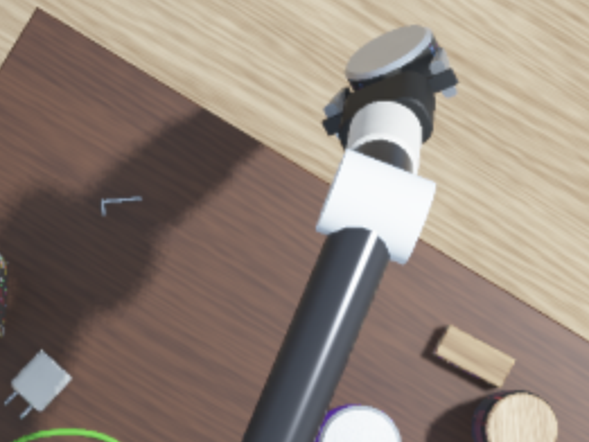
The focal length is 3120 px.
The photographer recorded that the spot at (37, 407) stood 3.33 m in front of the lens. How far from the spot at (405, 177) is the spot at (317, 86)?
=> 1.36 m
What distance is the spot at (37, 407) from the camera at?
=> 3.33 m
